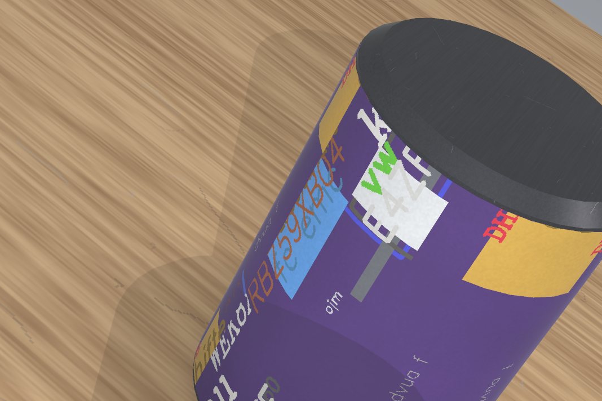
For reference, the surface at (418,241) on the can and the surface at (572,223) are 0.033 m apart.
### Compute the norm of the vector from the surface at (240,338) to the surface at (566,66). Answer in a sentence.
Measured point to point, the surface at (240,338) and the surface at (566,66) are 0.349 m apart.

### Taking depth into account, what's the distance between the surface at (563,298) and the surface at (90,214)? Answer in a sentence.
Measured point to point, the surface at (563,298) and the surface at (90,214) are 0.153 m apart.

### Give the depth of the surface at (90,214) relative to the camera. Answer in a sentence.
In camera coordinates, the surface at (90,214) has a depth of 0.379 m.

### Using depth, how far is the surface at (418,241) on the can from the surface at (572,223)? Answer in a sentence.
Measured in 3D, the distance from the surface at (418,241) on the can to the surface at (572,223) is 0.033 m.

